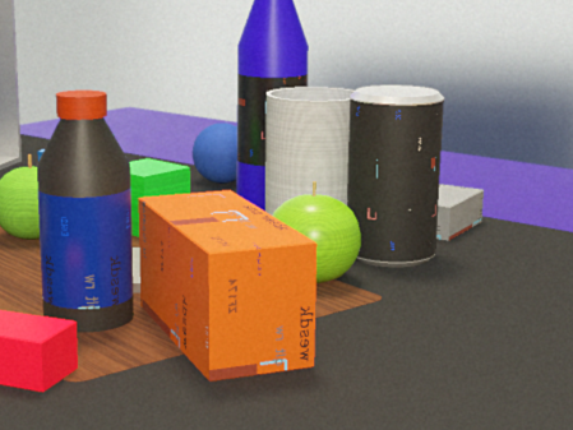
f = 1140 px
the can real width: 64 mm
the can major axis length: 127 mm
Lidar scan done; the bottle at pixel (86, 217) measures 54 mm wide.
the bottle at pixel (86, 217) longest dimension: 143 mm
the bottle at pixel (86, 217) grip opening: 54 mm
